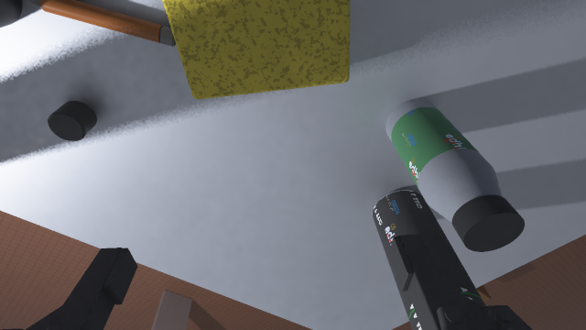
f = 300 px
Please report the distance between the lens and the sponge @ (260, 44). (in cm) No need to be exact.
18
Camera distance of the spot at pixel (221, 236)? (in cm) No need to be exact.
32
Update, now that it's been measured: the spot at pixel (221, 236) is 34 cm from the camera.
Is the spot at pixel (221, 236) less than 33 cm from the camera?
no
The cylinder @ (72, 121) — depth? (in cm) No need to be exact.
22
